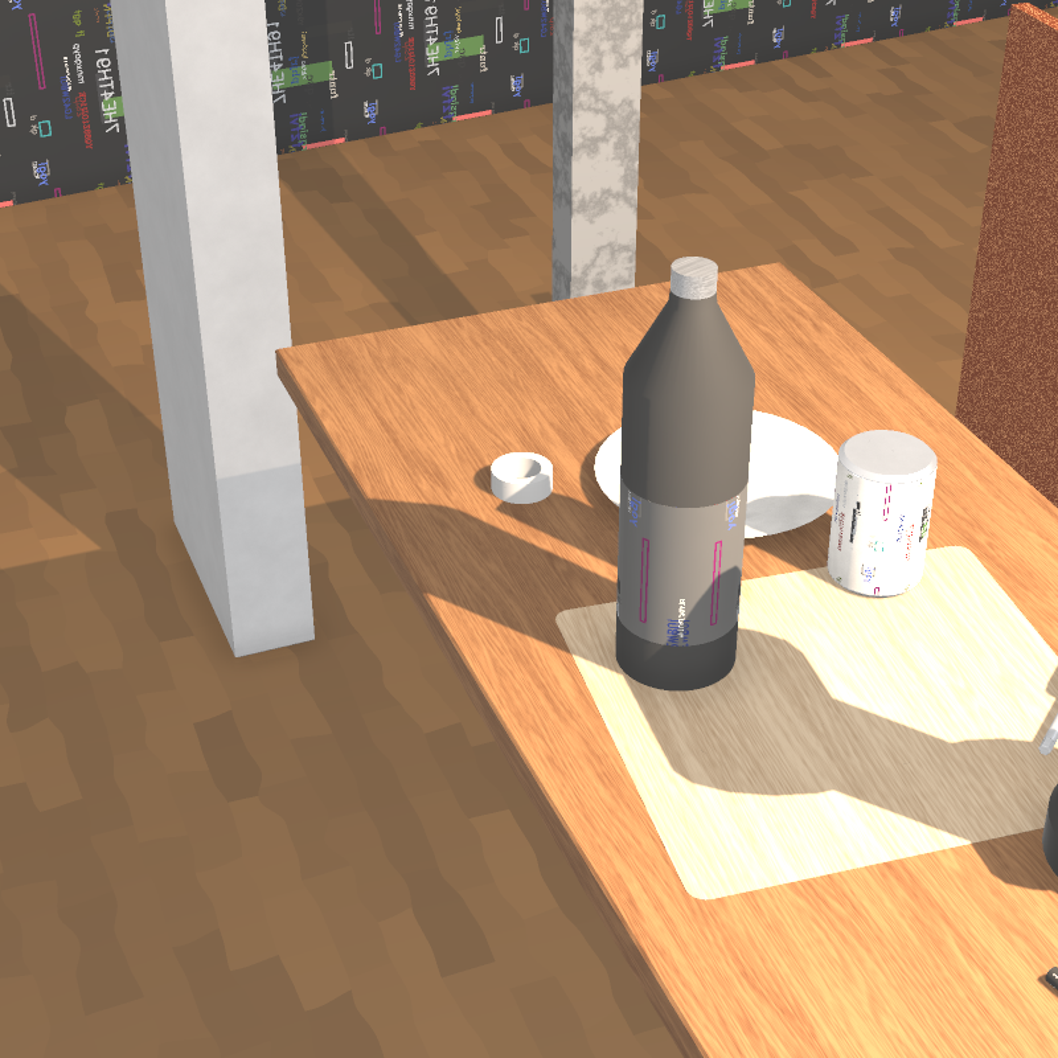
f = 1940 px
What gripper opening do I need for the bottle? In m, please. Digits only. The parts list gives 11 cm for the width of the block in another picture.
0.09

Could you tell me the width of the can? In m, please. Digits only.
0.07

